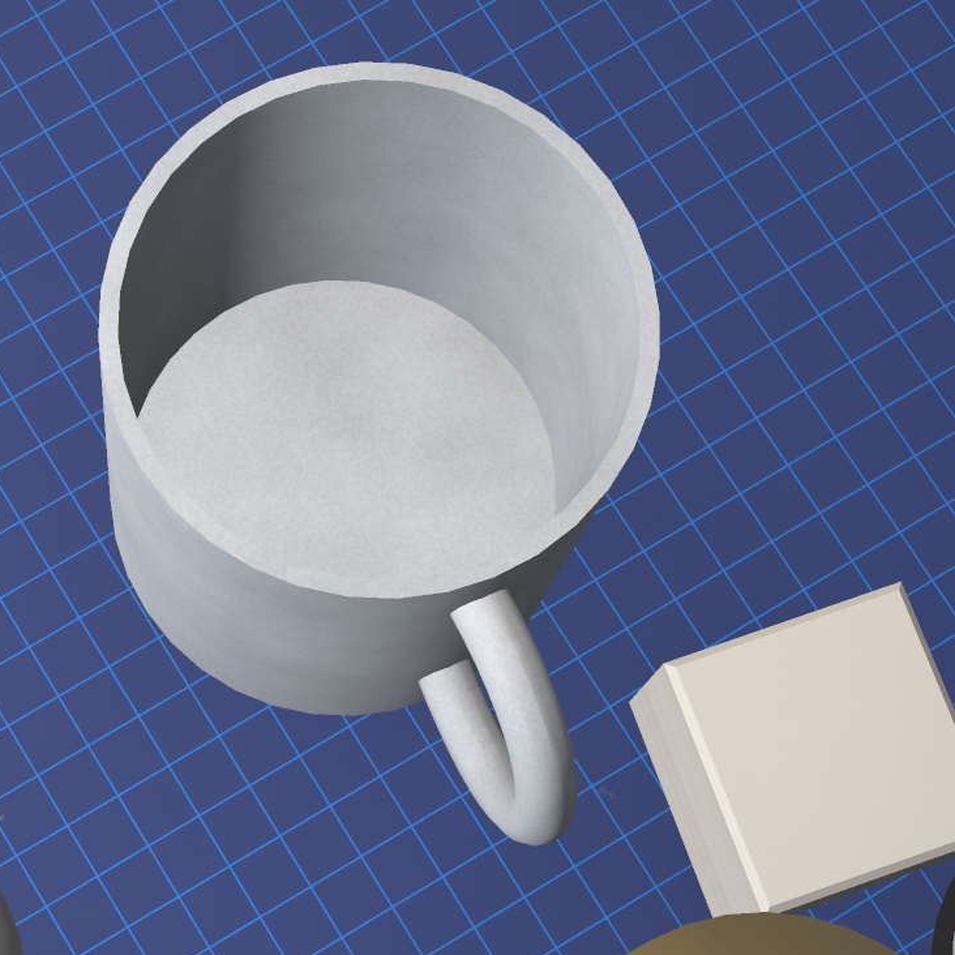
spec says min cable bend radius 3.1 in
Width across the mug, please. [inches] 3.1 in.
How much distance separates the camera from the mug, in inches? 21 in.
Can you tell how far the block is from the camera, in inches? 19 in.
